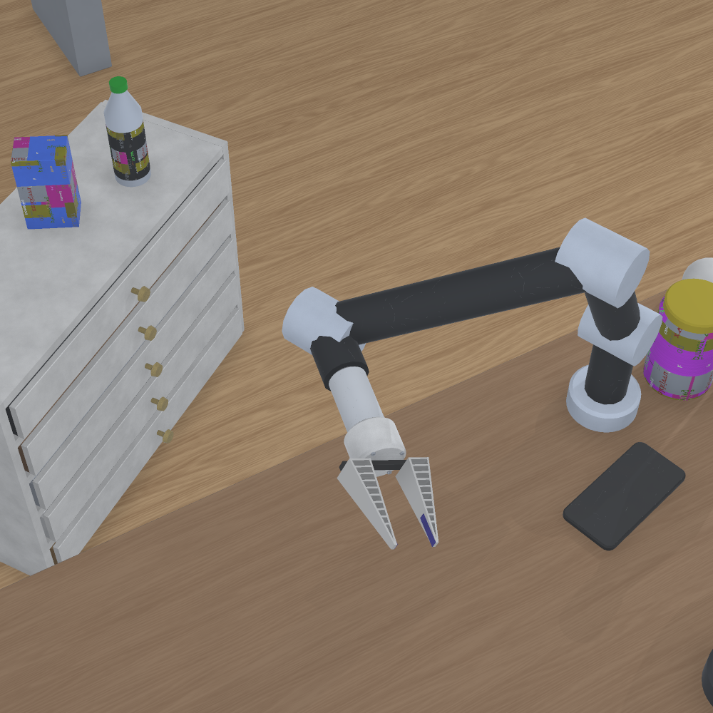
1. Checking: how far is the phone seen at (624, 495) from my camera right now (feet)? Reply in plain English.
Around 5.1 ft.
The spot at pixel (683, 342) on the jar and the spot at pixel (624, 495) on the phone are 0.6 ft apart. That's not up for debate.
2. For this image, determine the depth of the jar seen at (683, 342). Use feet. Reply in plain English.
It's 4.8 ft away.
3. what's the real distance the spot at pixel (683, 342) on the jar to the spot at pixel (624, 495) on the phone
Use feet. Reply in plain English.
I'll go with the given 0.6 ft.
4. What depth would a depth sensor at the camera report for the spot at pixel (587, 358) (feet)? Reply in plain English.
The depth is 5.2 ft.
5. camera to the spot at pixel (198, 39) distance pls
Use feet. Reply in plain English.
10.8 ft from the camera.
